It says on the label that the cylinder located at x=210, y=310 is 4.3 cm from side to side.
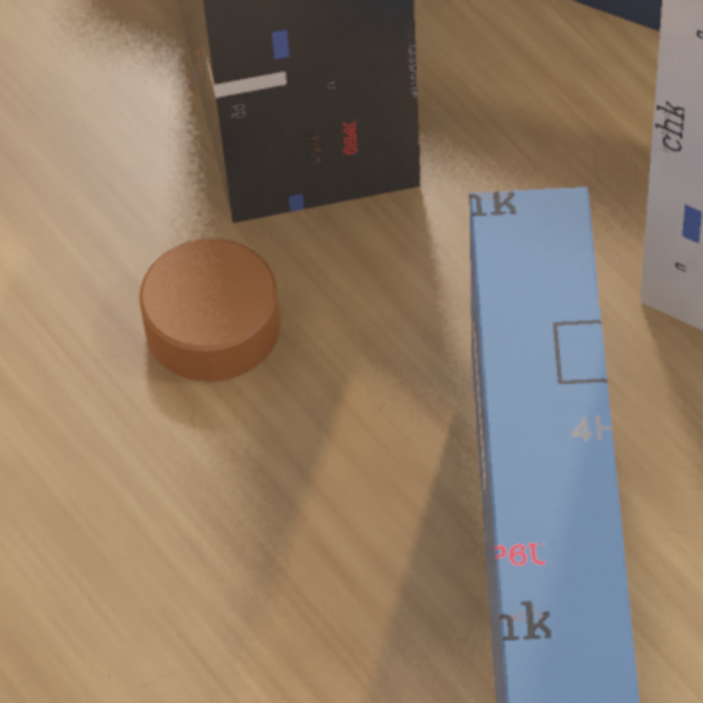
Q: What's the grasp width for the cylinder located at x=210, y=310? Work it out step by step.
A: Actual size = 4.3 cm (from the question)
No estimate is needed, so the answer is 4.3 cm.
